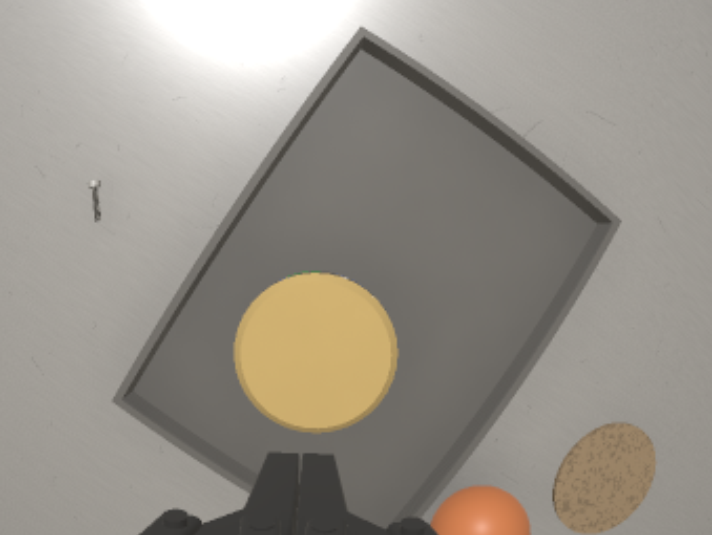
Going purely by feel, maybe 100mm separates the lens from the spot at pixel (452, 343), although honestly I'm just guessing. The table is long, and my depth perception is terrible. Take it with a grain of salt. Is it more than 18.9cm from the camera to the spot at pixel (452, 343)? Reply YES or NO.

YES.

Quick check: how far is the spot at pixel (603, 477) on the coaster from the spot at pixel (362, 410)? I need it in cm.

19.1cm.

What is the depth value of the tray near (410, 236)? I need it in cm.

29.1cm.

